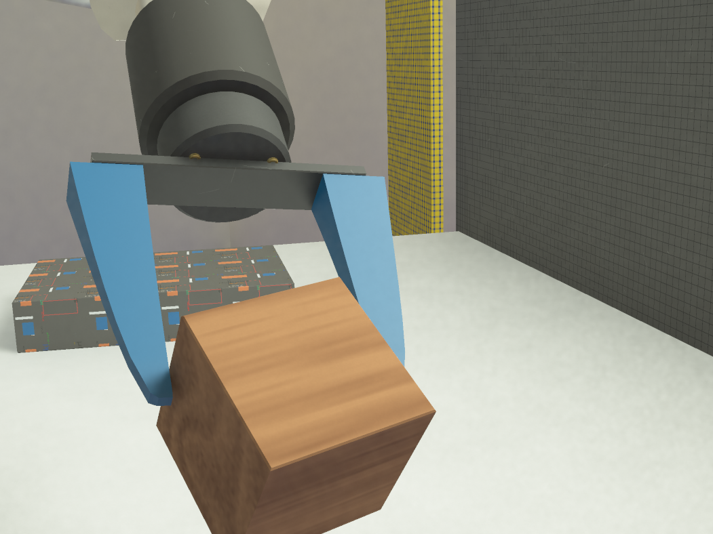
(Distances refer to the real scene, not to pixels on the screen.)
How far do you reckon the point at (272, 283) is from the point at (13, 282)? 46.1cm
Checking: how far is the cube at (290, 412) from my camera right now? 29.1cm
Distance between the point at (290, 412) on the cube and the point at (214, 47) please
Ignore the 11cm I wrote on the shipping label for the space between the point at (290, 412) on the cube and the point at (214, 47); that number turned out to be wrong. 19.2cm
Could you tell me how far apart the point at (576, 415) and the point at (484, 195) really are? 68.7cm
